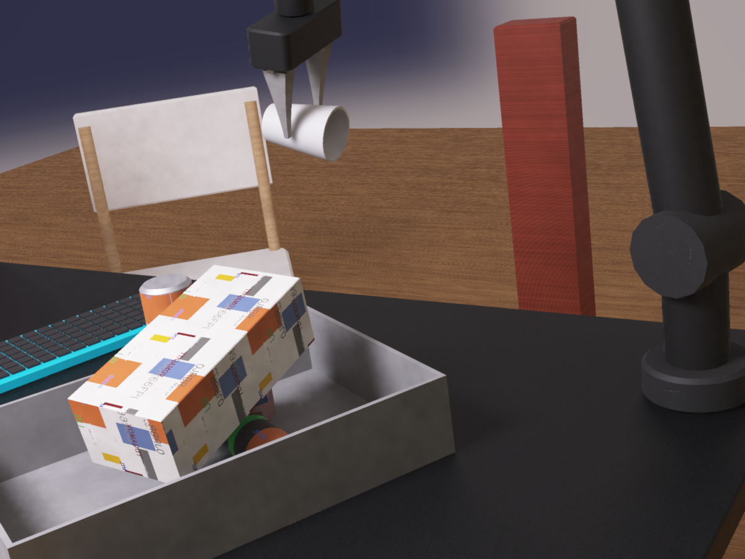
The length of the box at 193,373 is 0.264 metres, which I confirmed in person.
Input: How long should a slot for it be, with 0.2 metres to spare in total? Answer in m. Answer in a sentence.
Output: That comes to 0.464 metres.
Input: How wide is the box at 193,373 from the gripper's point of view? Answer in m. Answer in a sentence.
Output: Measured across, the box at 193,373 comes to 0.135 metres.
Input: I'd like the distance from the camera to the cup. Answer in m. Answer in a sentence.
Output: The camera sees the cup at a depth of 1.452 metres.
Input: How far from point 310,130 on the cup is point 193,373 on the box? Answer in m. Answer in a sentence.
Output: The 3D distance between point 193,373 on the box and point 310,130 on the cup comes to 0.549 metres.
